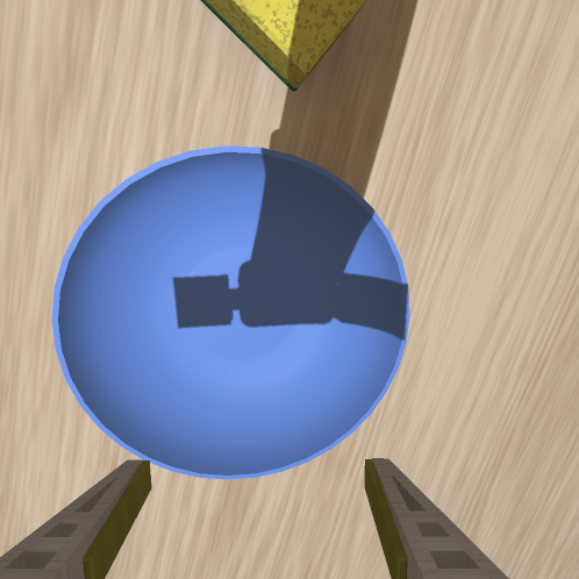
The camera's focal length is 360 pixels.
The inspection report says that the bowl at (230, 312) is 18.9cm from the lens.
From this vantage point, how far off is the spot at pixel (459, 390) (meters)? 0.228 metres
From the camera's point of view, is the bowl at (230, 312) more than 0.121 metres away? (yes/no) yes
